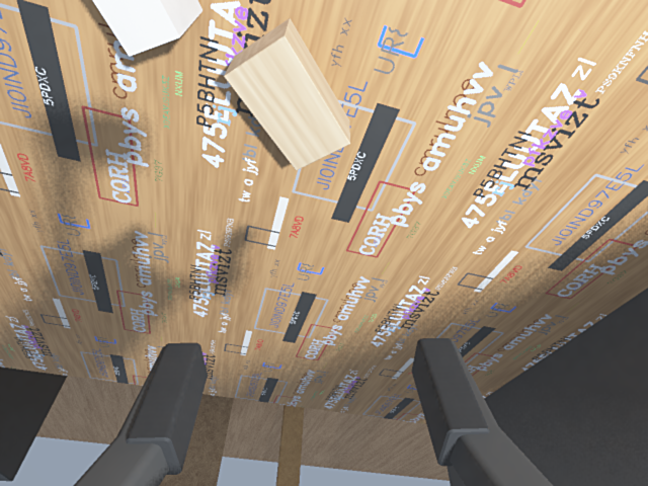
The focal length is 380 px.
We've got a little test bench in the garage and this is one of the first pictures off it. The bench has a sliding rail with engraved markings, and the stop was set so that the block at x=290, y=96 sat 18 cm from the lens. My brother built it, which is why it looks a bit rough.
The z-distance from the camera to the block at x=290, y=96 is 18 cm.
